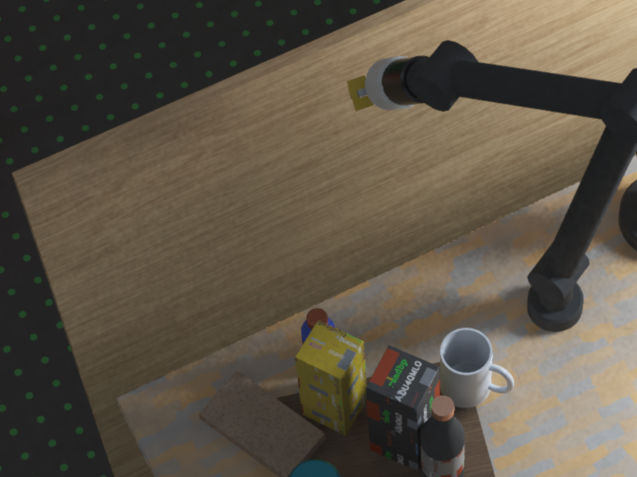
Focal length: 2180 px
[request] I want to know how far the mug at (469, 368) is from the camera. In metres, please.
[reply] 3.16
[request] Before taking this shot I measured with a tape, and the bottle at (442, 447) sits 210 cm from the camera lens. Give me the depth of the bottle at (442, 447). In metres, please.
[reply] 2.1
